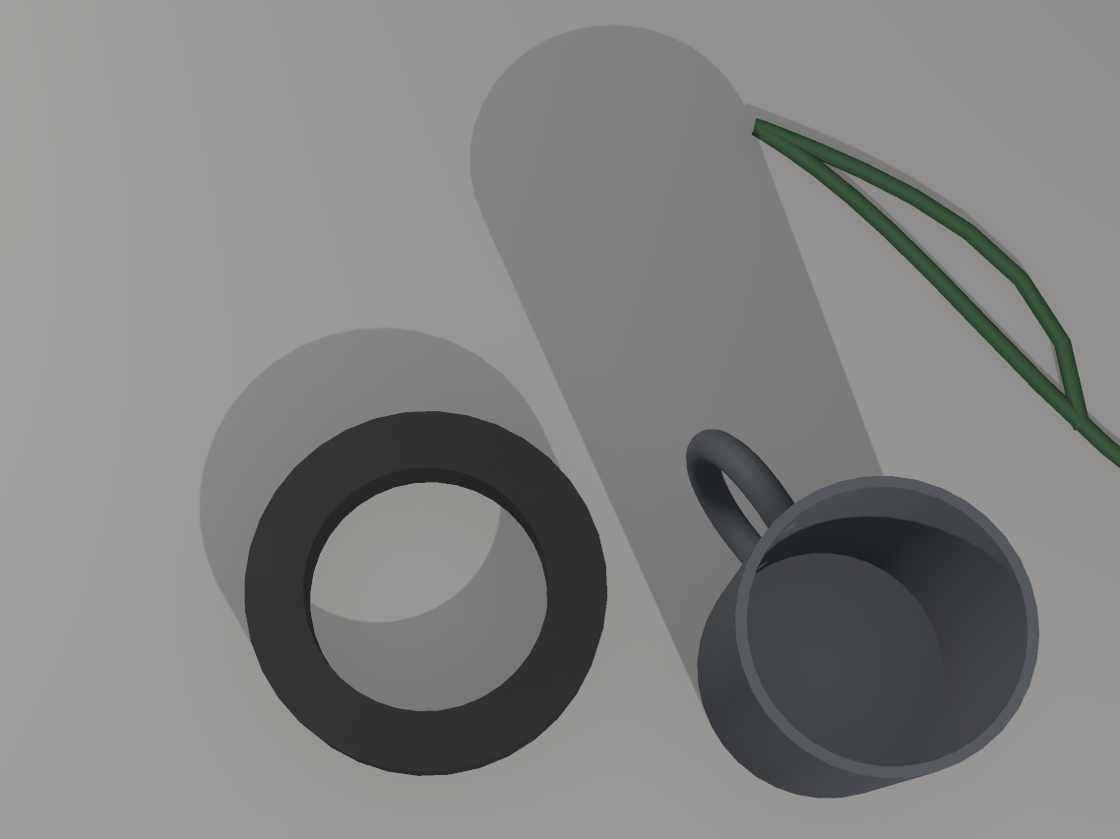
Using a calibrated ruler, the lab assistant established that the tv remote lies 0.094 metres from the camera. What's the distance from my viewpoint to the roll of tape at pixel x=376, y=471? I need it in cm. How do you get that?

Actual span ≈ 11.2 cm
Edge pixels: (286, 479), (568, 705)
Span in pixels = sqrt((568 - 286)^2 + (705 - 479)^2) = 361 px
Focal length ≈ 2090 px
Distance = focal length * actual span / span in pixels = 2090 * 11.2 / 361 = 64.8 cm
